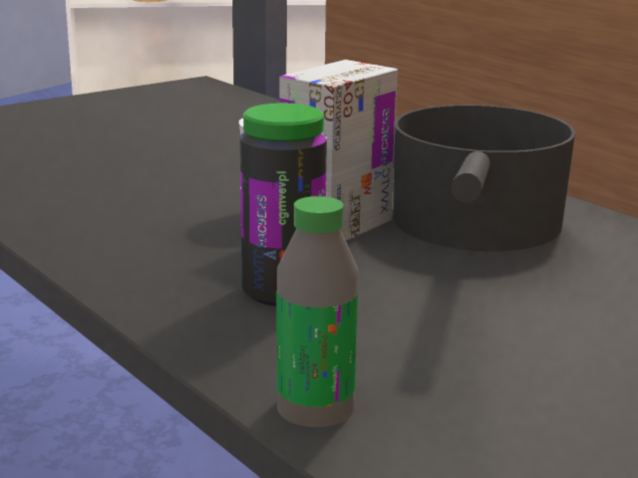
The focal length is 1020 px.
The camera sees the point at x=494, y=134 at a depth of 41.6 inches.
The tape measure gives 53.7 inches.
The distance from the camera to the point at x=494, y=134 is 53.7 inches.
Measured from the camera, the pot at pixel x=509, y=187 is 46.2 inches away.
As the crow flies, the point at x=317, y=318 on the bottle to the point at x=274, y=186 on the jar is 9.1 inches.
